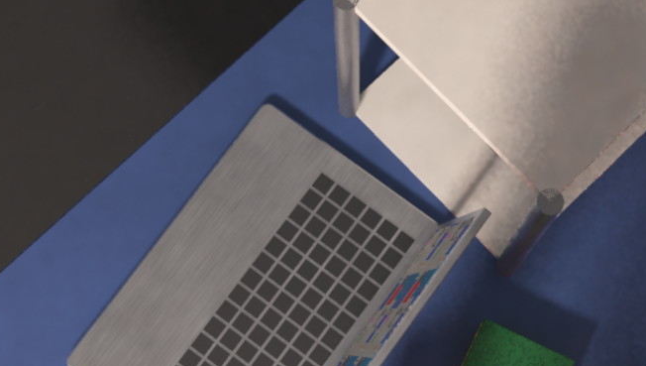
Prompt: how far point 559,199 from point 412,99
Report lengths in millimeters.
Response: 370 millimetres

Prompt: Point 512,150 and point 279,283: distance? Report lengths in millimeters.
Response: 375 millimetres

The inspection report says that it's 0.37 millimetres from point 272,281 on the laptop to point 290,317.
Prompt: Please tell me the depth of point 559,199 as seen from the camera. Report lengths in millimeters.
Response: 1059 millimetres

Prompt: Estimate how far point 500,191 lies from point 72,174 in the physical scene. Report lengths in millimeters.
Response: 858 millimetres

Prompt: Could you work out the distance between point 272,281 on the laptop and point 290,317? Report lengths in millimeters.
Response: About 39 millimetres, going by the photo. Is 0.37 millimetres a typo?

